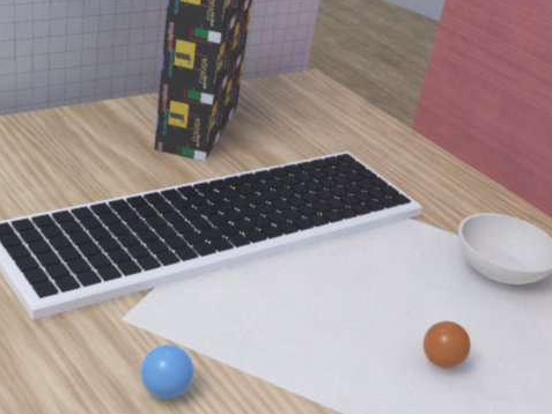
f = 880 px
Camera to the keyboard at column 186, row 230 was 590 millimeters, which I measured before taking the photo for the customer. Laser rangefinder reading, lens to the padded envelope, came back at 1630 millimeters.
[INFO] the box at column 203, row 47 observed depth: 653 millimeters
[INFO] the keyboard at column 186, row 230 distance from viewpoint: 590 millimeters
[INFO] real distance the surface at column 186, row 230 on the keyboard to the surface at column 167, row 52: 150 millimeters
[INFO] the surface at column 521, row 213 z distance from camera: 709 millimeters
